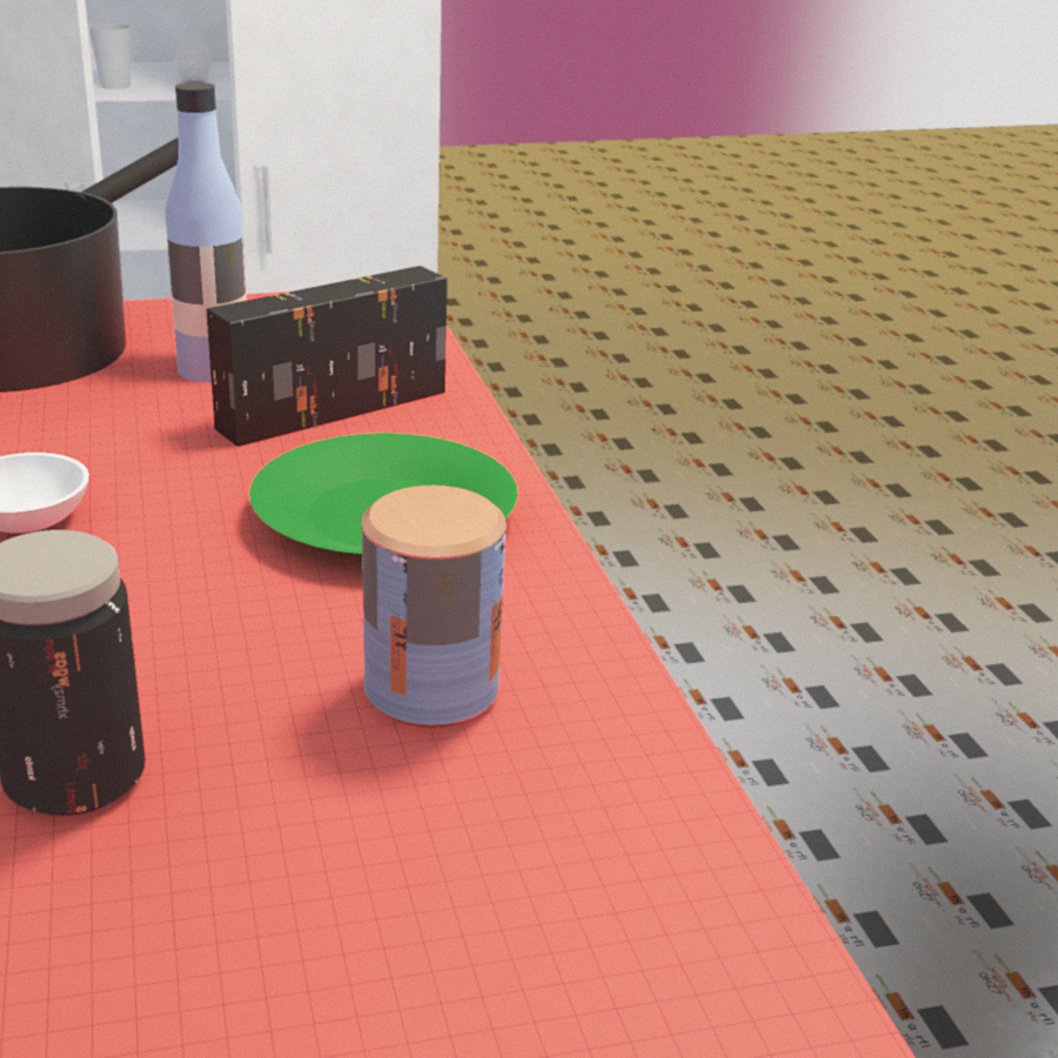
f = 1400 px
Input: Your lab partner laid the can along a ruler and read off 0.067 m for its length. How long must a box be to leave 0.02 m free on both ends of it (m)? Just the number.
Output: 0.107
